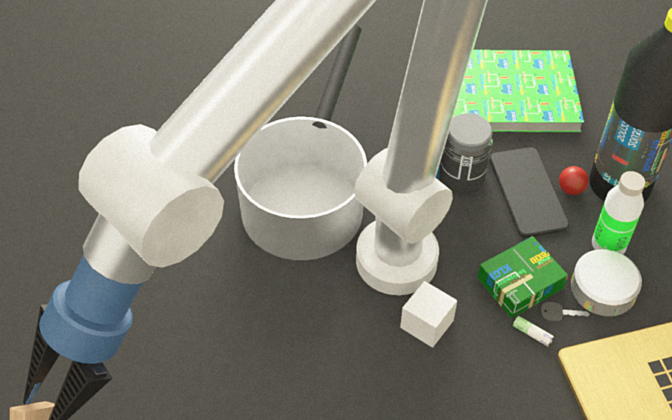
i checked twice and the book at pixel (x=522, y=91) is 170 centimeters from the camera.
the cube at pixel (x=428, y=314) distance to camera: 138.9 centimeters.
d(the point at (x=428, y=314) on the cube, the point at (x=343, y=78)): 42.2 centimeters.
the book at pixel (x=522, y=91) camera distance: 170 centimeters.
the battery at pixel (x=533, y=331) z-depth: 142 centimeters.
